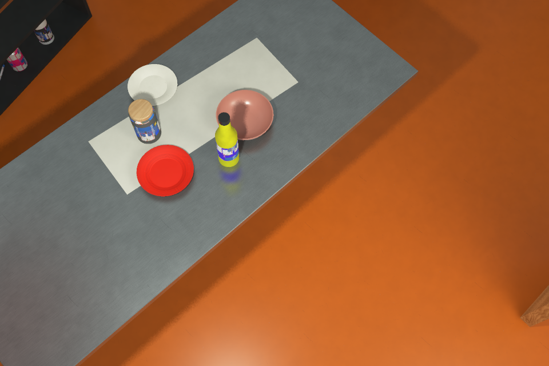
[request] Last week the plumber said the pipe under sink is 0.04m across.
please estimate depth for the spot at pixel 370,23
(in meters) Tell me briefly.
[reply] The camera sees the spot at pixel 370,23 at a depth of 2.72m.
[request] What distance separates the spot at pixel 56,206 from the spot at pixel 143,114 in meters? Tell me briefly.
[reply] The spot at pixel 56,206 and the spot at pixel 143,114 are 0.36m apart.
